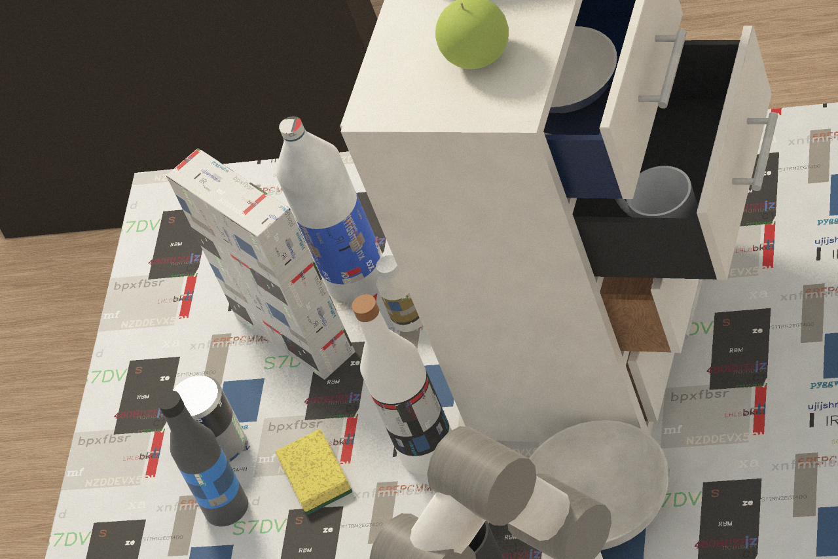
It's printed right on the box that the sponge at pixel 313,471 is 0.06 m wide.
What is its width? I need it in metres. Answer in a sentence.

The sponge at pixel 313,471 measures 0.06 m across.

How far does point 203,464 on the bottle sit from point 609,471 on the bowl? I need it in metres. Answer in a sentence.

The 3D distance between point 609,471 on the bowl and point 203,464 on the bottle comes to 0.46 m.

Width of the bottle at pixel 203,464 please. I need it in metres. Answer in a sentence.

The true width of the bottle at pixel 203,464 is 0.05 m.

